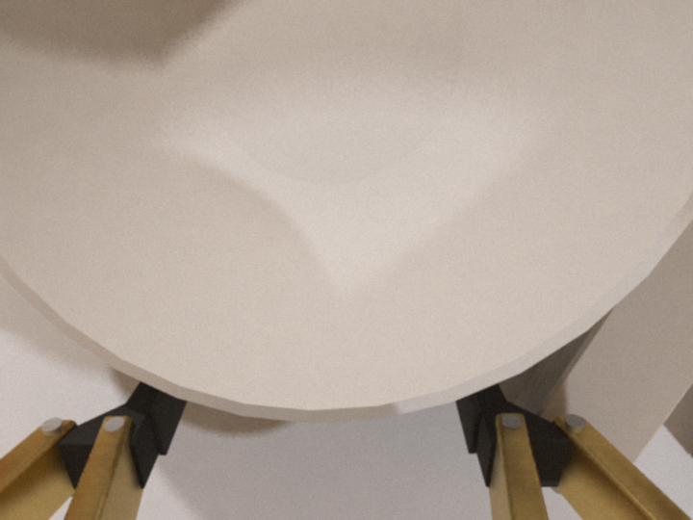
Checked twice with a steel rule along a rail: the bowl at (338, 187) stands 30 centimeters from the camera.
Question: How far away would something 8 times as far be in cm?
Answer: 240 centimeters

